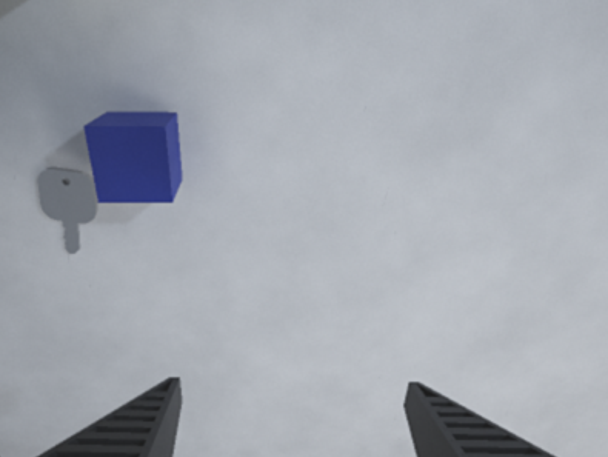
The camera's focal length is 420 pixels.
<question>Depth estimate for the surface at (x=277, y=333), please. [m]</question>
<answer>0.262m from the camera.</answer>
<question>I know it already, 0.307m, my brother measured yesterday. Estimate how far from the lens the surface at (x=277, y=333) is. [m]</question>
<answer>Depth: 0.307m.</answer>
